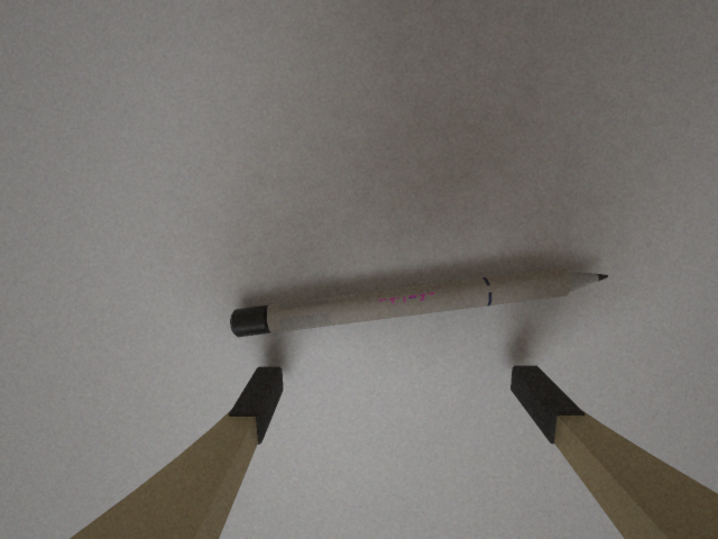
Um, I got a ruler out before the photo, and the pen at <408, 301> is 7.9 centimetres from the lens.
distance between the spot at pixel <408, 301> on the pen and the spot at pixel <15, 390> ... 10.2 centimetres
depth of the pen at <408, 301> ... 7.9 centimetres
